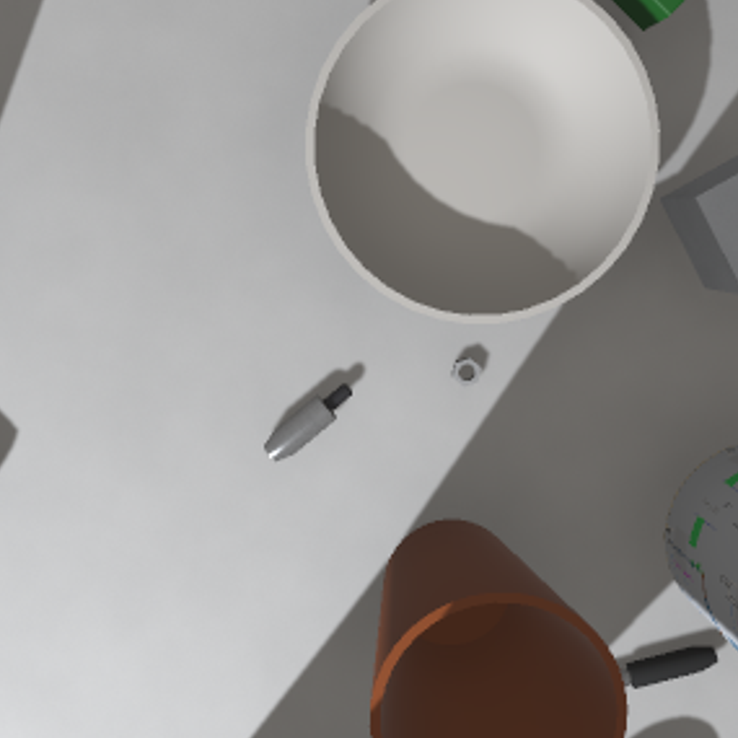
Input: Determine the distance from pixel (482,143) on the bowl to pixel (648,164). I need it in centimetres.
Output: A straight line from pixel (482,143) on the bowl to pixel (648,164) would be 6 cm long.
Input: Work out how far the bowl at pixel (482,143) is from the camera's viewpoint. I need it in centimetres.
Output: The camera is separated from the bowl at pixel (482,143) by 39.1 cm.
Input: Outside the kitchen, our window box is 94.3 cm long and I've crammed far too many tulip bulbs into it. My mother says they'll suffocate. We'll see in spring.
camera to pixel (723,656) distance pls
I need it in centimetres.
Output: The depth at pixel (723,656) is 42.9 cm.
